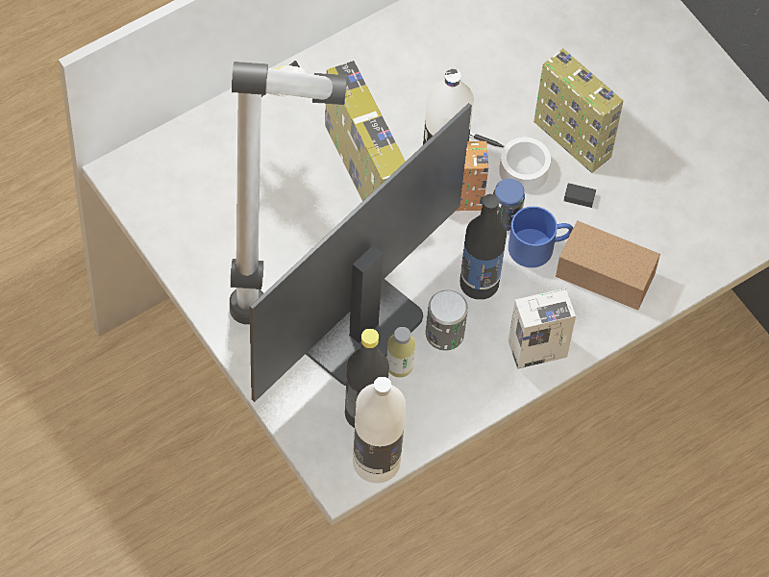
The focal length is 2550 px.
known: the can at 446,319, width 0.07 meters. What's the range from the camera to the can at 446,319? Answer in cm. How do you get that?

Real span = 7.0 cm, as given
Edges: (427, 318), (465, 322)
Apparent span = √((465 − 427)² + (322 − 318)²) = 38 px
Depth = focal length × real span ÷ apparent span = 2550 × 7.0 ÷ 38 = 469.7 cm
